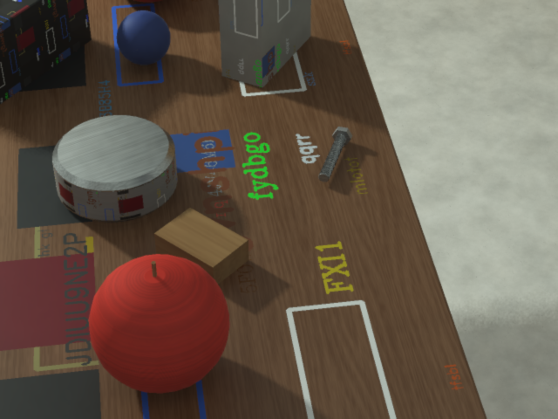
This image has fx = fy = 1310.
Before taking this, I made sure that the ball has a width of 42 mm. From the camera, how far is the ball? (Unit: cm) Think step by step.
True size = 4.2 cm (as stated)
Edges: (117, 37), (170, 37)
Size in pixels = 170 - 117 = 53 px
Distance from the camera = focal length * true size / size in pixels = 1310 * 4.2 / 53 = 103.8 cm
